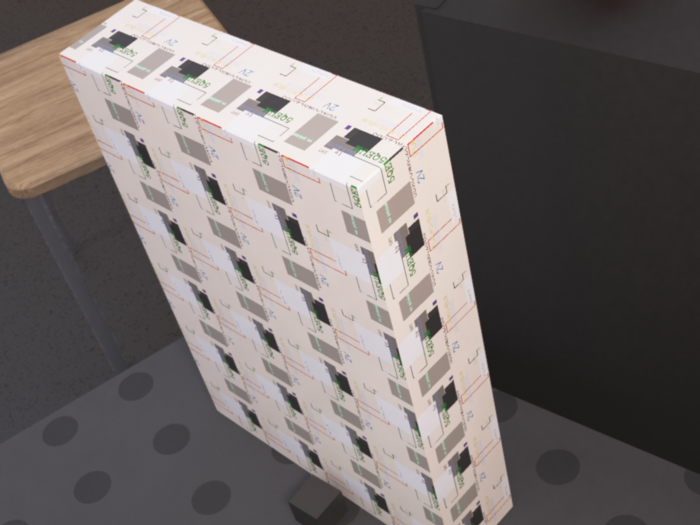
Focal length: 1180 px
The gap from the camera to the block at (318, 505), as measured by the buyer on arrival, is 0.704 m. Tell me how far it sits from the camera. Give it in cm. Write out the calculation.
Depth ~ 70.4 cm, as given
There's nothing to calculate: the depth is 70.4 cm.
